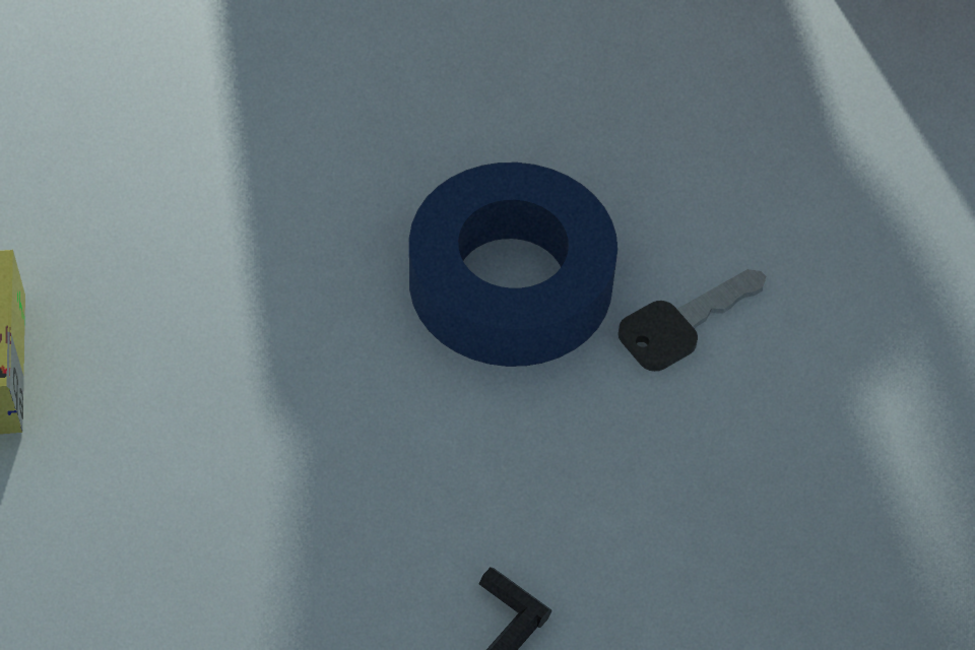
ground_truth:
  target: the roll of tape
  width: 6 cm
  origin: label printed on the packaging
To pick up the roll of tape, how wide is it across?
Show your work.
Actual size = 6.0 cm, as given
No estimate is needed, so the answer is 6.0 cm.
